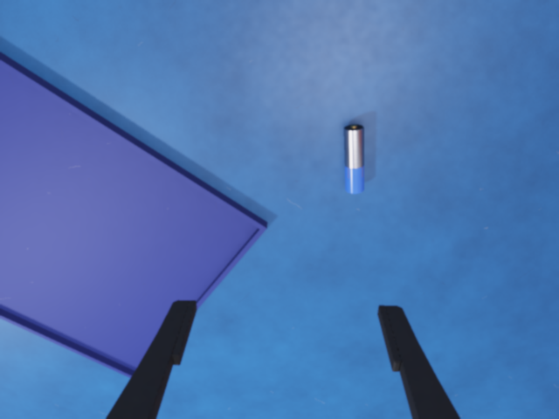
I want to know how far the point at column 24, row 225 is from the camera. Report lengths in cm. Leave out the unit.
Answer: 34.4
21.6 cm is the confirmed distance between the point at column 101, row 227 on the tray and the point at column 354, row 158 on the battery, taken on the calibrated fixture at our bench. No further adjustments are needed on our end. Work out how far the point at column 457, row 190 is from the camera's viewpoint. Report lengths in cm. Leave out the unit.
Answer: 32
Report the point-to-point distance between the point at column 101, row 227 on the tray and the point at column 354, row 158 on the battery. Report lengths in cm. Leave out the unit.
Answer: 21.6
